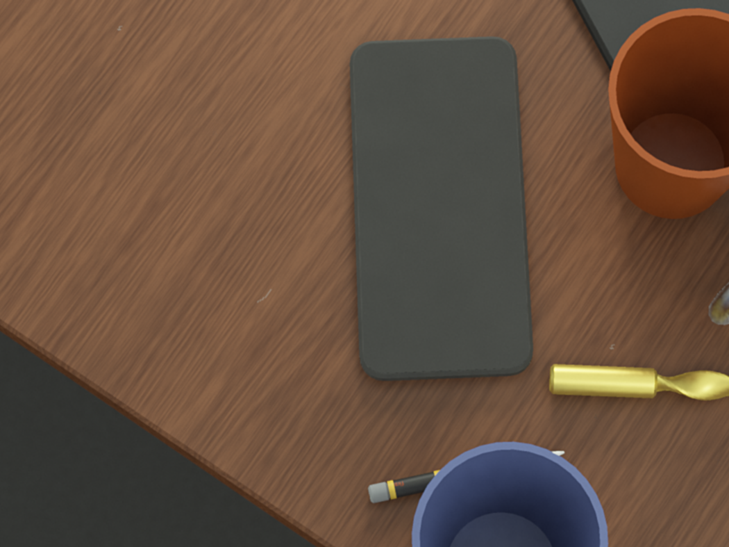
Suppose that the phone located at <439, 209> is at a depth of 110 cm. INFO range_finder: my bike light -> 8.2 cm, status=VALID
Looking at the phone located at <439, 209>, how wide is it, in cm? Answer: 9.1 centimetres
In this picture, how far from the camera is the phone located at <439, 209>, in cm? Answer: 110 centimetres
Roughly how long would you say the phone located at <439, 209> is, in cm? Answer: 19.1 centimetres
